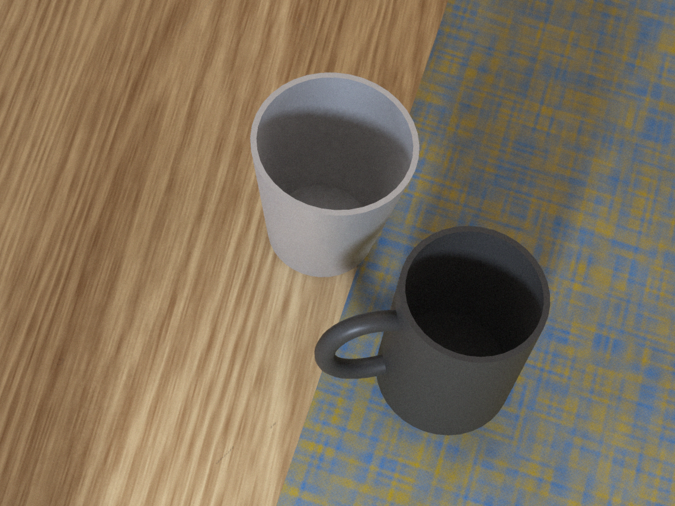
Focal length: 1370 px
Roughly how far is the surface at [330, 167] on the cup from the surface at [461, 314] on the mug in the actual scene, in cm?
10.6 centimeters.
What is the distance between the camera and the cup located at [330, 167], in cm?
73.7 centimeters.
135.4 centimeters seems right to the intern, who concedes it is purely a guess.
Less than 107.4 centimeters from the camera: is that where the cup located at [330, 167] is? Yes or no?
Yes.
